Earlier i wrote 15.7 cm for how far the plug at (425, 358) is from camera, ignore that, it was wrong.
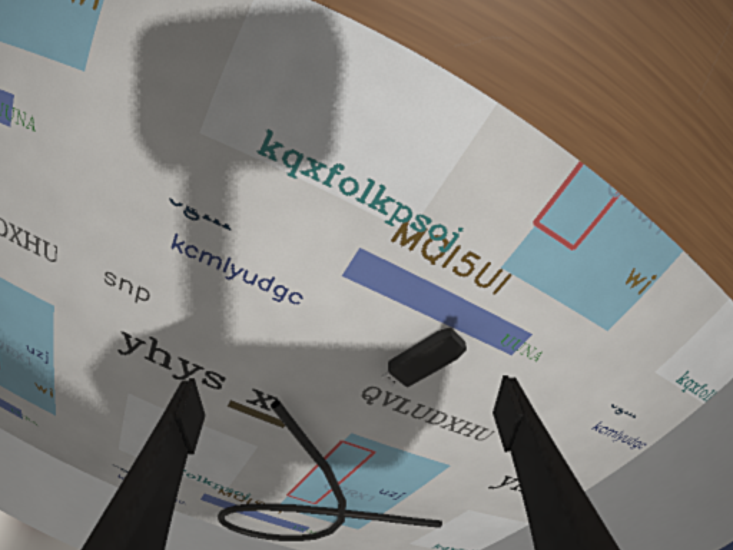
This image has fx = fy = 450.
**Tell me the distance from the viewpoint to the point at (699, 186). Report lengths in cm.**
About 15.2 cm

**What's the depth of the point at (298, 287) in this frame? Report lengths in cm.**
About 18.7 cm

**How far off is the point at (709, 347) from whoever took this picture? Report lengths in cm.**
About 20.1 cm

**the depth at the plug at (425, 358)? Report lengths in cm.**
About 19.7 cm

